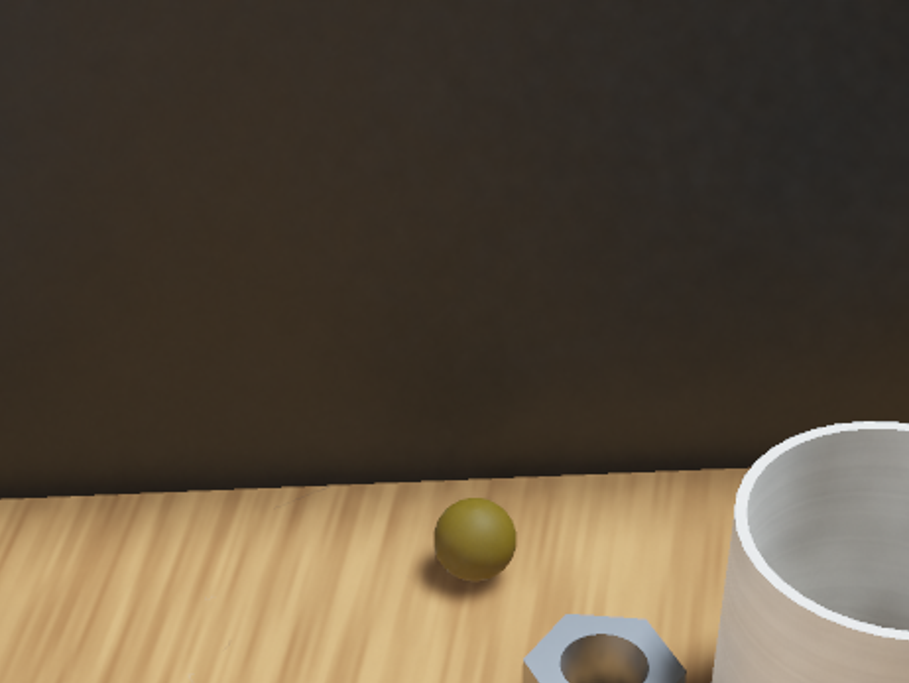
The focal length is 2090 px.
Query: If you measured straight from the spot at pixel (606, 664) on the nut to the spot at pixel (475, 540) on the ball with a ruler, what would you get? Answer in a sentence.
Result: That's roughly 54 millimetres.
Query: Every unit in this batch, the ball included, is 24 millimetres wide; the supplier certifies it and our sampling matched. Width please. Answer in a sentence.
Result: It's 24 millimetres.
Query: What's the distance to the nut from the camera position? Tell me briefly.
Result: 581 millimetres from the camera.
